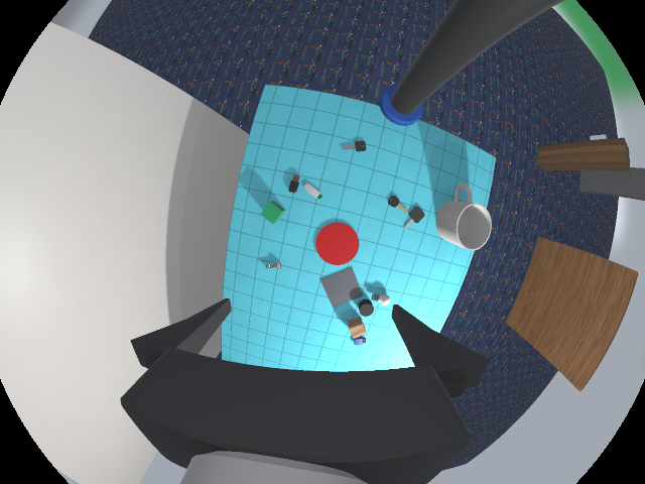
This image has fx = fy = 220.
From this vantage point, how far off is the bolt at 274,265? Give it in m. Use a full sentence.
In camera coordinates, the bolt at 274,265 has a depth of 0.436 m.

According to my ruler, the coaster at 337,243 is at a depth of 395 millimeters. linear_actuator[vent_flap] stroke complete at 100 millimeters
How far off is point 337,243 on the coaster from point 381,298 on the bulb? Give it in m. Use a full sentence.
The vector from point 381,298 on the bulb to point 337,243 on the coaster has a length of 0.138 m.

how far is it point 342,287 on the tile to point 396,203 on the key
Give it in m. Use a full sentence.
The 3D distance between point 342,287 on the tile and point 396,203 on the key comes to 0.19 m.

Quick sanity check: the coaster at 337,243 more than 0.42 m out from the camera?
Nope

